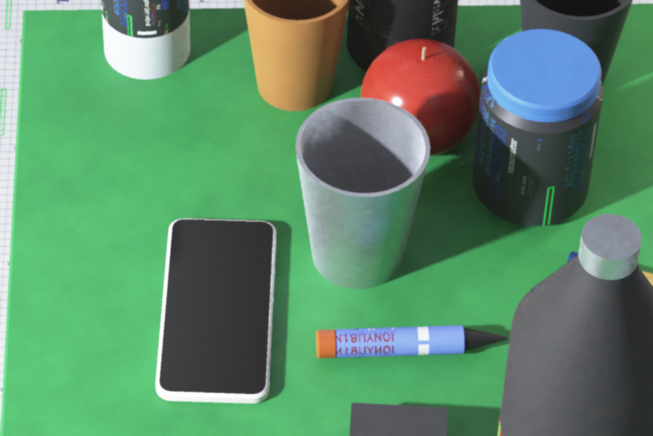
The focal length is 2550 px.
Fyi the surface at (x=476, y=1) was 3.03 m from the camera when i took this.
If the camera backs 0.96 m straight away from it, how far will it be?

3.99 m

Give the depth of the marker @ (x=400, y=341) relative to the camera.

about 1.6 m

